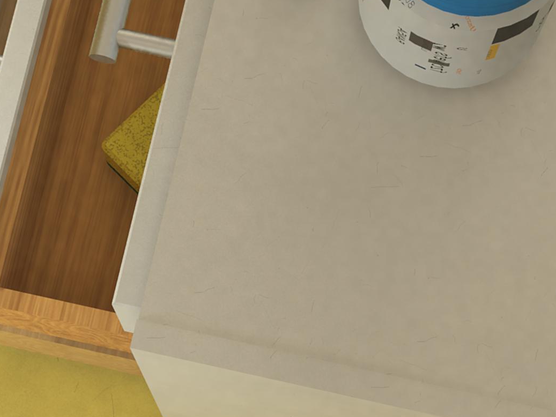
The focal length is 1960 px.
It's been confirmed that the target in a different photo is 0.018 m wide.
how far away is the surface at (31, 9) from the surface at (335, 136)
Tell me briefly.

0.175 m or so.

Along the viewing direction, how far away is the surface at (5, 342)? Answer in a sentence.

That's 0.934 m.

